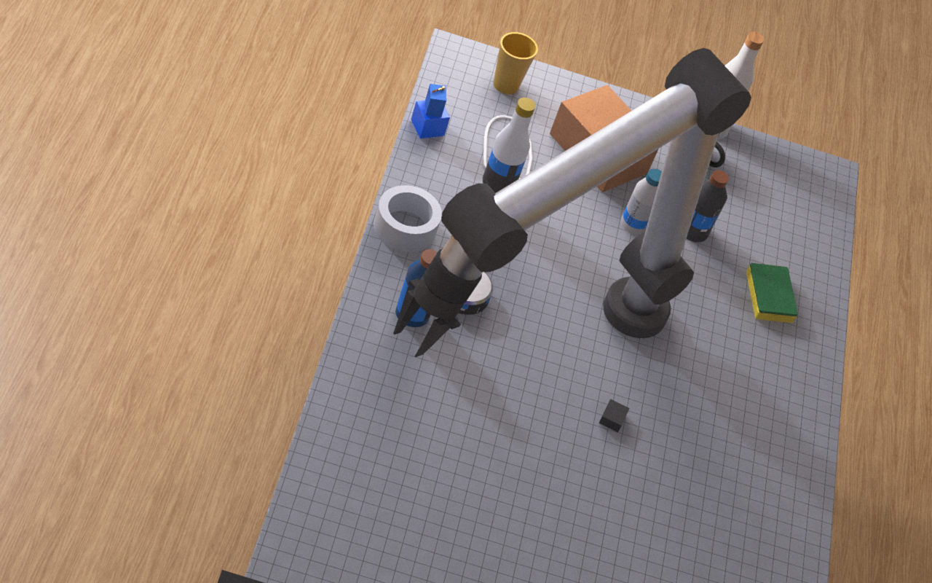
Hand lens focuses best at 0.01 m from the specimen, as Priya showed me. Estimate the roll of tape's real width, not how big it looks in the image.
0.1 m.
